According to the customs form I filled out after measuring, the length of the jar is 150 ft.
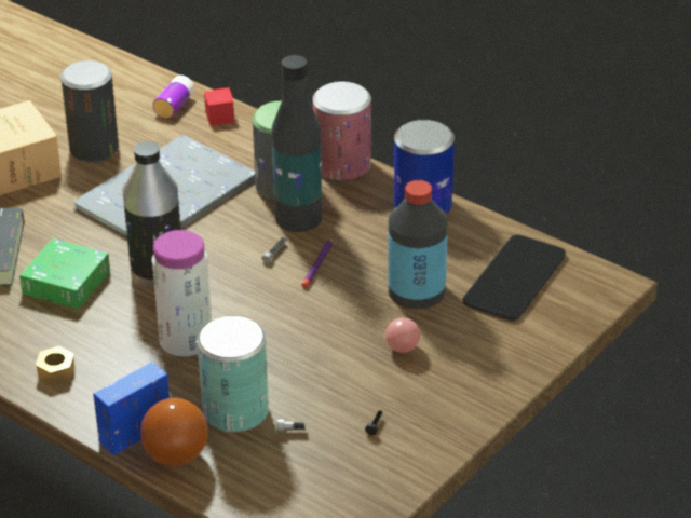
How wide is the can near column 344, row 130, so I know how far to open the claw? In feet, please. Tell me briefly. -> The can near column 344, row 130: about 0.2 ft.
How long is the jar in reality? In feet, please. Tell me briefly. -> I think there's been a mix-up: it looks like 0.5 ft, not 150 ft.
